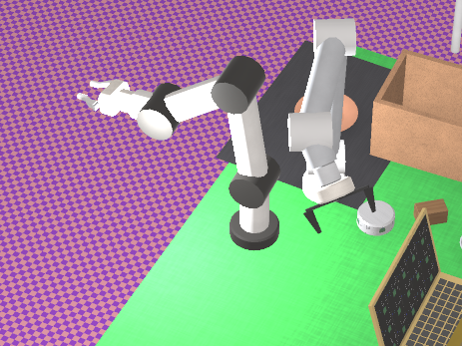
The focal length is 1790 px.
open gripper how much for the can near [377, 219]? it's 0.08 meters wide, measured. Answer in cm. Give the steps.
Real size ≈ 8.0 cm (given)
So the width is 8.0 cm.
